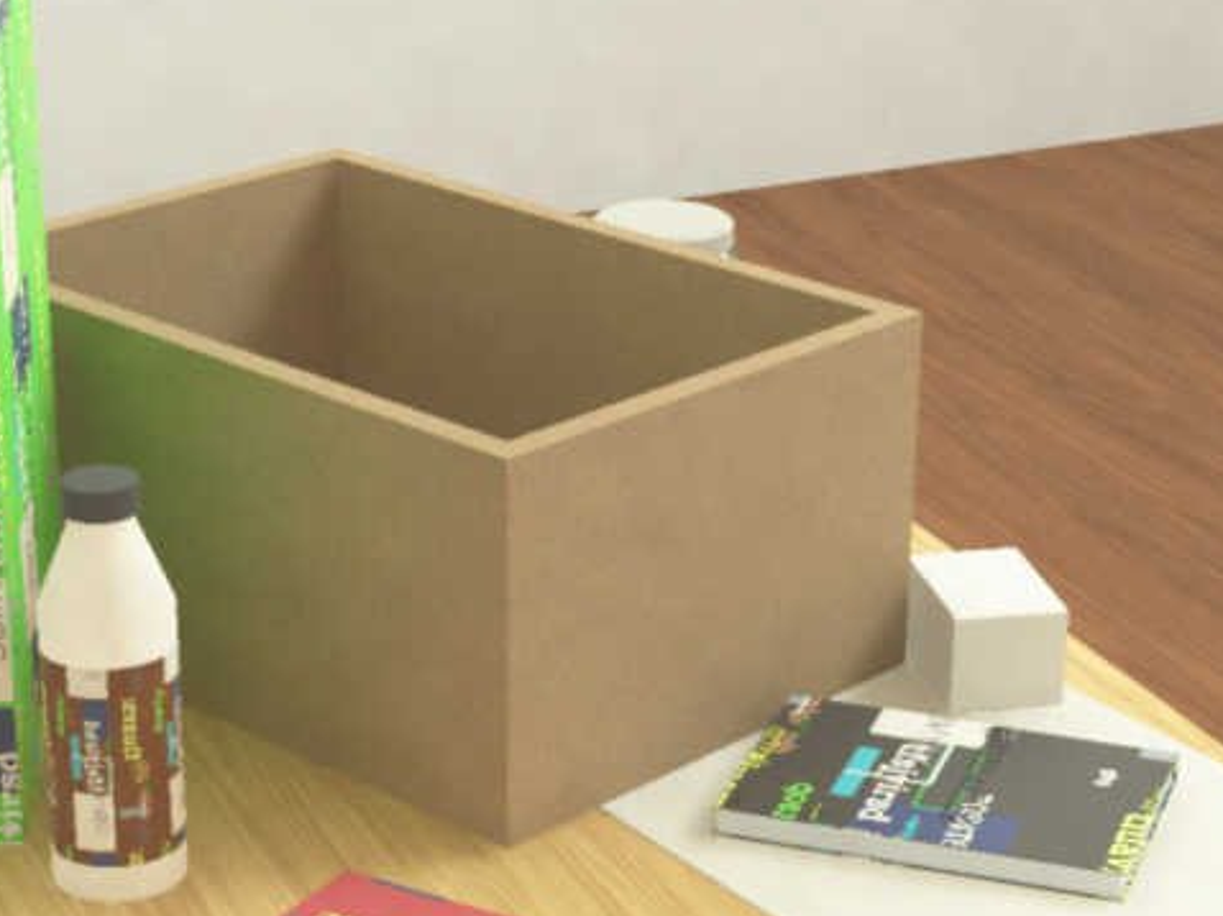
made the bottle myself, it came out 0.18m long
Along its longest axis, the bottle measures 0.18m.
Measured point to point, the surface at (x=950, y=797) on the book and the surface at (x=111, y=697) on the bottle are 0.36m apart.
